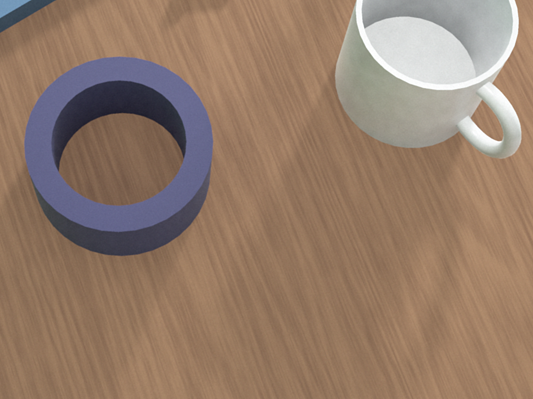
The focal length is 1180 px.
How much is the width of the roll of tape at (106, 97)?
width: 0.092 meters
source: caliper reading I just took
0.092 meters
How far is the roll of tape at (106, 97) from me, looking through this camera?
0.61 meters
